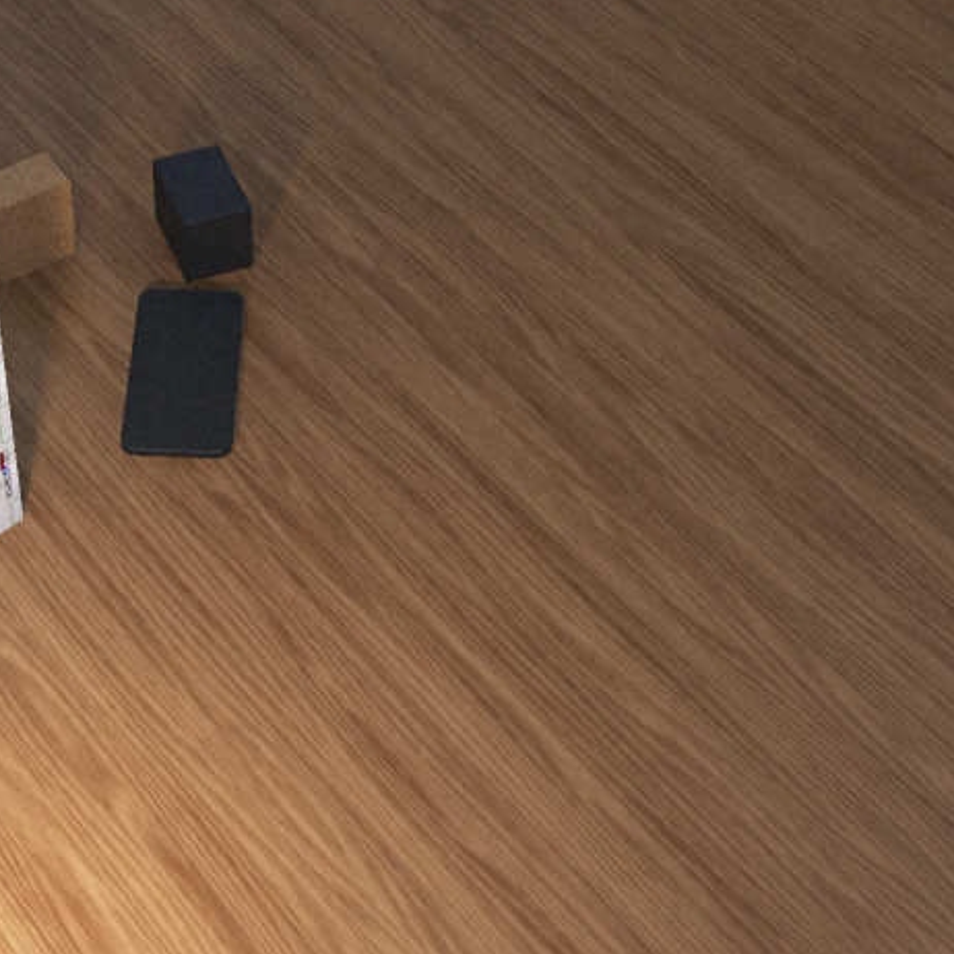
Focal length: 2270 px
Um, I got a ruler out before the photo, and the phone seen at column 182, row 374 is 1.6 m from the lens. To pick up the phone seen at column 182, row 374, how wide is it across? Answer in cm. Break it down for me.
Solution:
Depth = 160.0 cm (your figure)
Edge pixels: (130, 369), (235, 378)
Size in pixels = sqrt((235 - 130)^2 + (378 - 369)^2) = 105 px
Actual size = depth * size in pixels / focal length = 160.0 * 105 / 2270 = 7.4 cm
